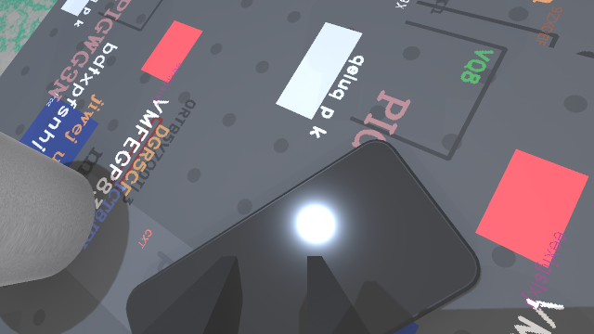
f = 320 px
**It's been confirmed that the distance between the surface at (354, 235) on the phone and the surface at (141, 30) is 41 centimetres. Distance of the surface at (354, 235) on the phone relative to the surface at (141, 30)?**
41 centimetres

